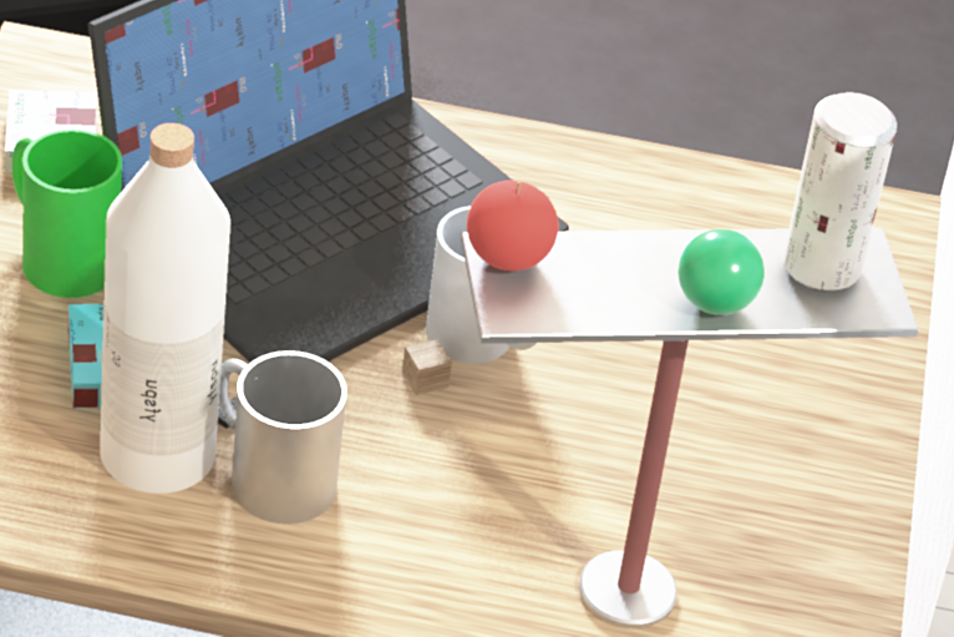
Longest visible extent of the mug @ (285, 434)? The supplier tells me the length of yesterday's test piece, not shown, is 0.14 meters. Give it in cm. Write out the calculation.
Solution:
Depth: about 228.3 cm
Opposite edges: (282, 352), (282, 522)
Apparent span = 522 - 352 = 170 px
Focal length: about 3070 px
Actual span = depth * apparent span / focal length = 228.3 * 170 / 3070 = 12.6 cm
